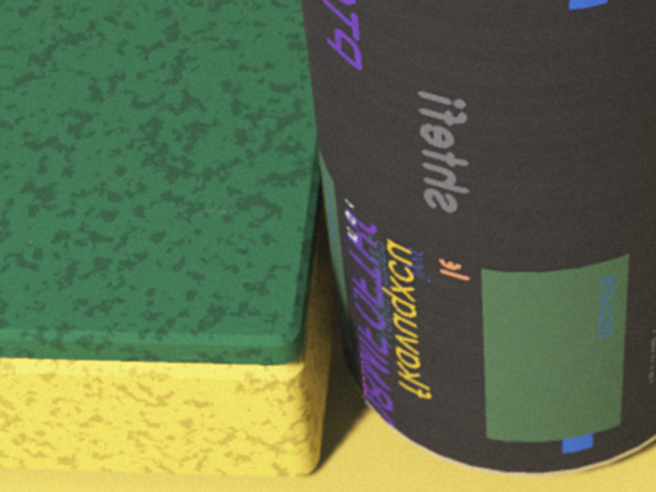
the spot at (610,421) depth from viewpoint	26.8 cm.
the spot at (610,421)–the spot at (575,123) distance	5.8 cm.
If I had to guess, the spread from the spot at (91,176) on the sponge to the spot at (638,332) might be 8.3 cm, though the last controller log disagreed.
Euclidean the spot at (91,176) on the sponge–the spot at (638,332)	7.6 cm.
